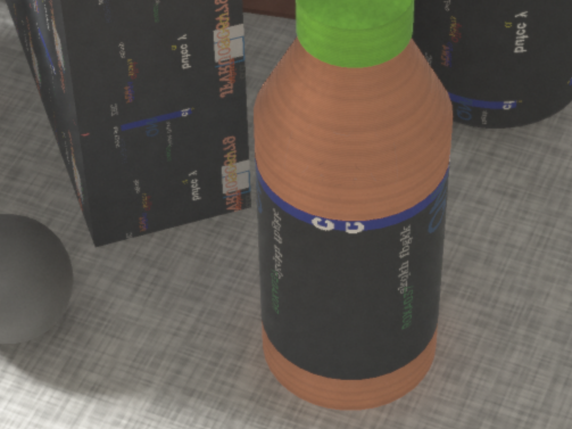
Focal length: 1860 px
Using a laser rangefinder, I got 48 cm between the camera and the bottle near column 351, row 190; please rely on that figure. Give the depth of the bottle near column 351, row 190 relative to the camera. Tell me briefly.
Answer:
The depth of the bottle near column 351, row 190 is 48 cm.
